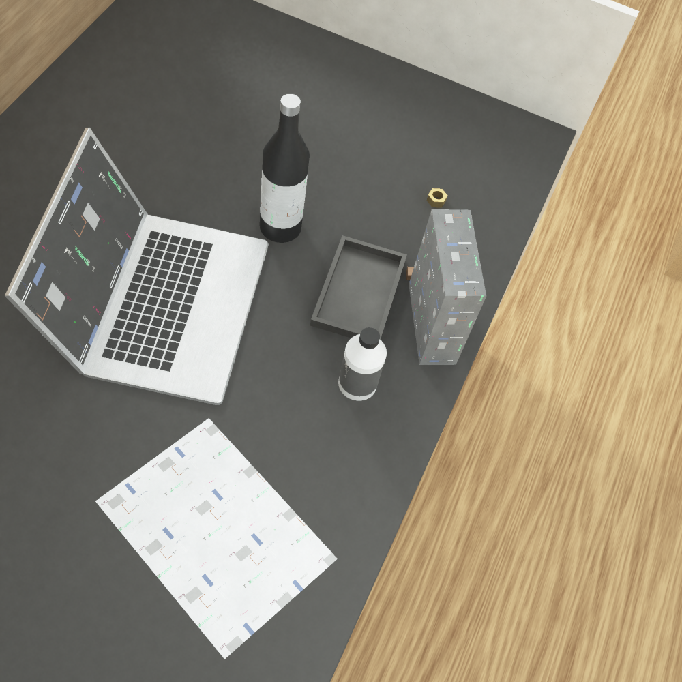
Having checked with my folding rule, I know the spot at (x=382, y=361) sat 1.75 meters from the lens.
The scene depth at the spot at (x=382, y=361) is 1.75 meters.
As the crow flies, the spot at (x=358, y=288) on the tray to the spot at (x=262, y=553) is 0.65 meters.
